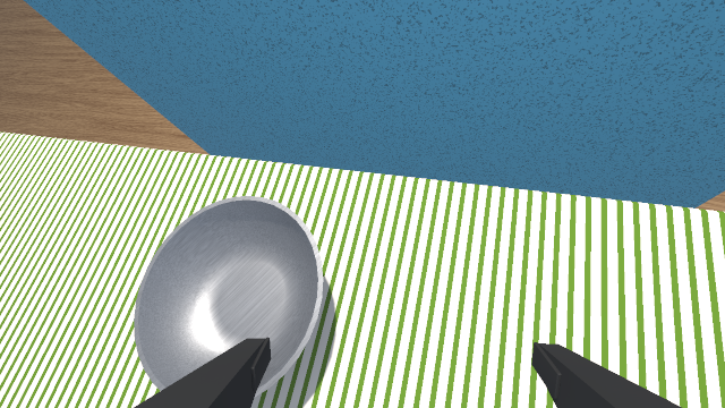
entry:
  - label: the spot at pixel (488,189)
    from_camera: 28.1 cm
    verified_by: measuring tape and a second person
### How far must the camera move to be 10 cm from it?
18.1 cm

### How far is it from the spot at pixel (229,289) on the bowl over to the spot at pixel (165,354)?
6.3 cm

